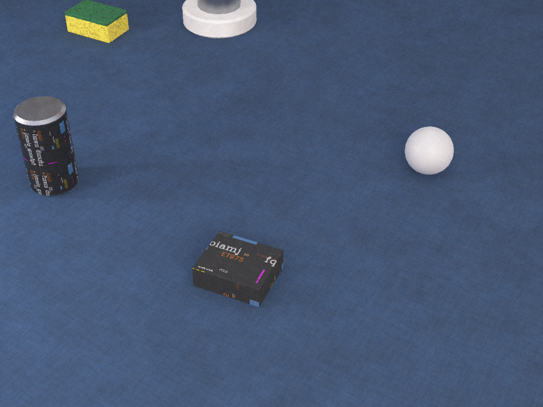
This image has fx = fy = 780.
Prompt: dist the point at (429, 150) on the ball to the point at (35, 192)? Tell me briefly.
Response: Just about 21 inches.

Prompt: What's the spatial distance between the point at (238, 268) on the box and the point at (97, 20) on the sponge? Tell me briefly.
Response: 26 inches or so.

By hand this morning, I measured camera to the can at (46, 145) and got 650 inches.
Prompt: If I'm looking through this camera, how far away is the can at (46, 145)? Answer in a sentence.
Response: It looks closer to 39.4 inches, so I'd double-check that 650 inches.

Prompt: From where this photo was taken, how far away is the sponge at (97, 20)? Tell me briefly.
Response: 53.8 inches from the camera.

